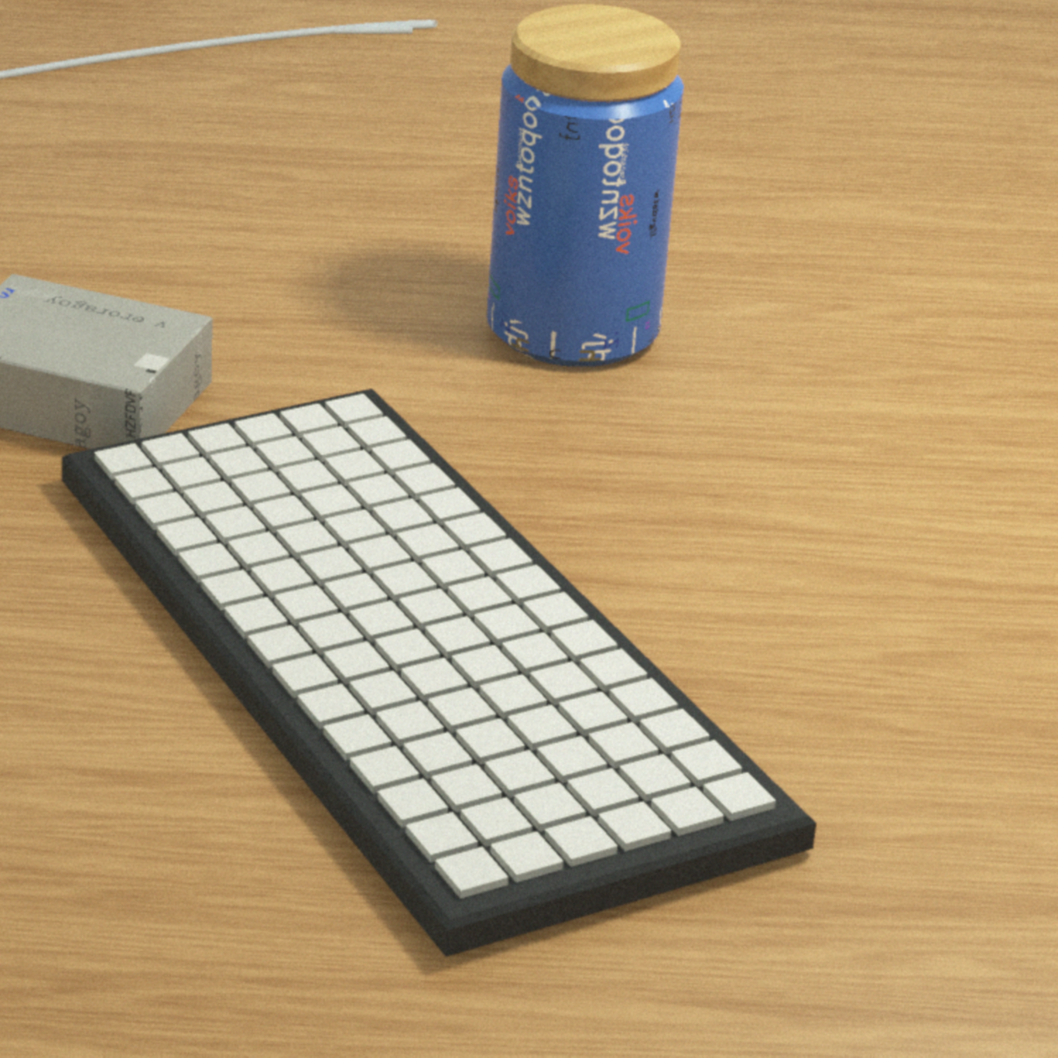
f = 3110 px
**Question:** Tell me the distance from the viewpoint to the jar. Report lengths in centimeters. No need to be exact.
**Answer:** Close to 120 cm.

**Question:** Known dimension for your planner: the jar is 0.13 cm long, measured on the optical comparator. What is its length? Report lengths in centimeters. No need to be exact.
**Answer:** About 14 cm, going by the photo. Is 0.13 cm a typo?

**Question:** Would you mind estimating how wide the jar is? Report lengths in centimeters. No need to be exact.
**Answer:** 7 cm or so.

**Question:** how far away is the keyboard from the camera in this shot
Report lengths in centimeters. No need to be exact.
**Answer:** 103 cm.

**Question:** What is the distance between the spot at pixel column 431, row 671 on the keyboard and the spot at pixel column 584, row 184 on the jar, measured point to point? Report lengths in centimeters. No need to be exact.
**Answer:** Around 25 cm.

